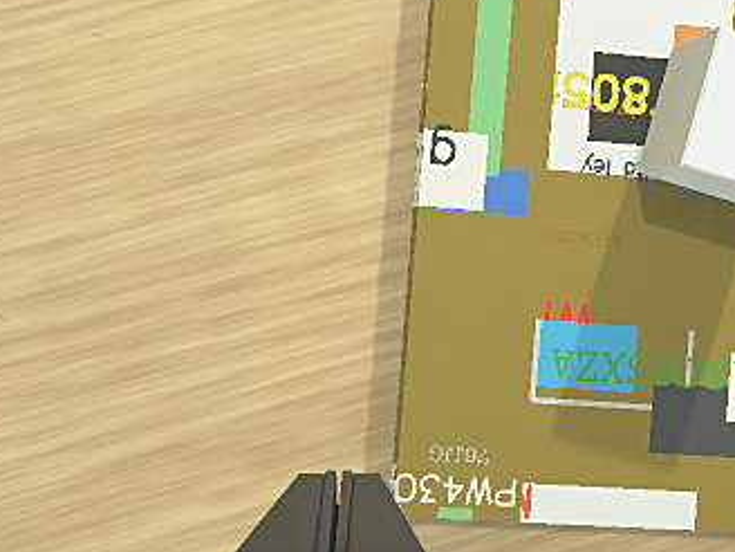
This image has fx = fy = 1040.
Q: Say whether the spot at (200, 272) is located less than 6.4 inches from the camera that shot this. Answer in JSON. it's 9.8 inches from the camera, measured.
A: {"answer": false}
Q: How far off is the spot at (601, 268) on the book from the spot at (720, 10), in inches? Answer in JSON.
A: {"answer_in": 2.7}
